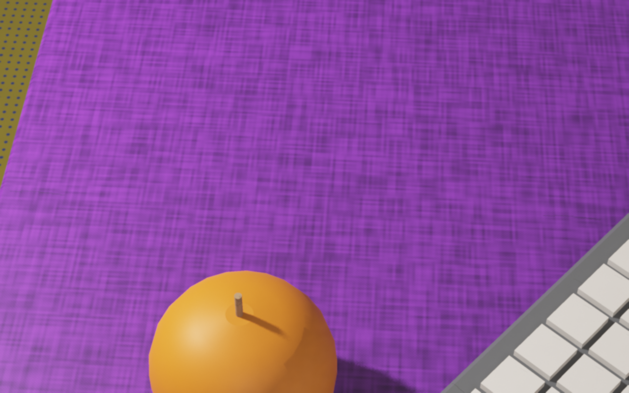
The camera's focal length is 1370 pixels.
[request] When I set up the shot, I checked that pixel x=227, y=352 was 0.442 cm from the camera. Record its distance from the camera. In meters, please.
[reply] Roughly 0.442 m. The 0.442 cm figure must have the wrong number or unit.
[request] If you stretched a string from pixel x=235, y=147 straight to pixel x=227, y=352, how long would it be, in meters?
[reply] 0.154 m
